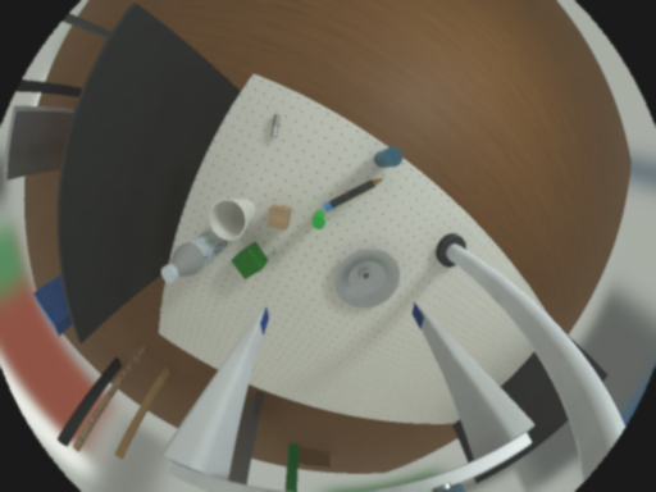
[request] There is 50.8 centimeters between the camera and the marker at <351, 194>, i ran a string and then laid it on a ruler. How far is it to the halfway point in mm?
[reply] It works out to 254 mm.
